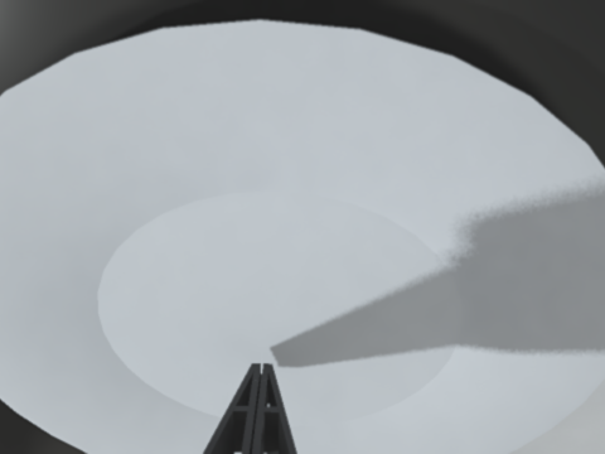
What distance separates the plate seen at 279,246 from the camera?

13.4 cm

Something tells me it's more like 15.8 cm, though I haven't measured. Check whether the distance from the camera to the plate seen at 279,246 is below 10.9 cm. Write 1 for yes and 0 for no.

0

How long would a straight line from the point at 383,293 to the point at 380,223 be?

2.7 cm

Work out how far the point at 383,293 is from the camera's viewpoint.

14.5 cm

